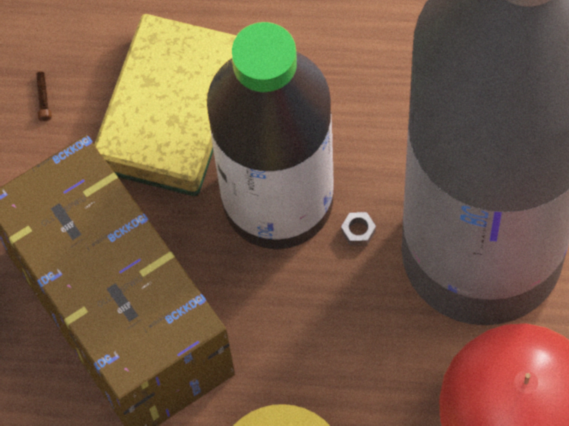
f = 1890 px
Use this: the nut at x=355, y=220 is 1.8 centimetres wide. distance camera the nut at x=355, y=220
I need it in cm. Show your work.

True size = 1.8 cm (from the question)
Opposite edges: (341, 229), (374, 229)
Size in pixels = 374 − 341 = 33 px
Distance from the camera = focal length × true size / size in pixels = 1890 × 1.8 / 33 = 103.1 cm
